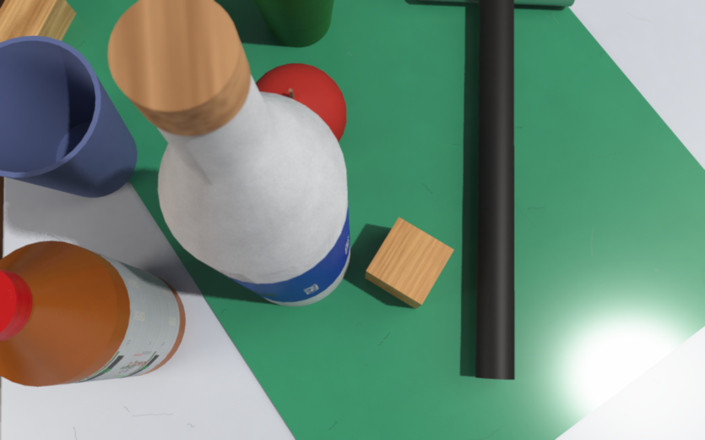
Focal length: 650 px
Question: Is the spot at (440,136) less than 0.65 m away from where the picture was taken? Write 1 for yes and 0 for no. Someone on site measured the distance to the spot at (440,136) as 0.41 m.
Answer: 1

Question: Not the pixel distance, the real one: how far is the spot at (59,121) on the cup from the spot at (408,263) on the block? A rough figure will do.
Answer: 0.23 m

